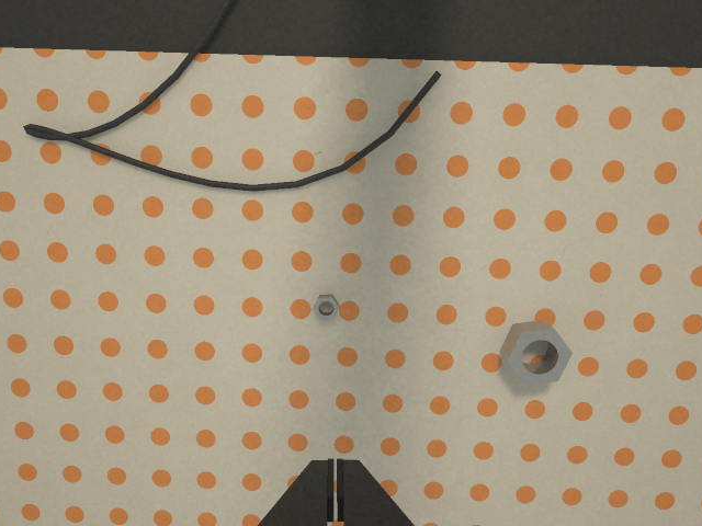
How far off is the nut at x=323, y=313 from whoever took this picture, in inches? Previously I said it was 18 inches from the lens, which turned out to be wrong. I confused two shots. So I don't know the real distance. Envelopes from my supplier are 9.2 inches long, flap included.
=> 15.3 inches.
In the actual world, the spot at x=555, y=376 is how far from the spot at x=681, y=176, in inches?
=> 6.3 inches.
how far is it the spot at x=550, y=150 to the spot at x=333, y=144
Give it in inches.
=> 5.7 inches.
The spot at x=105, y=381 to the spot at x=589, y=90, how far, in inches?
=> 15.6 inches.
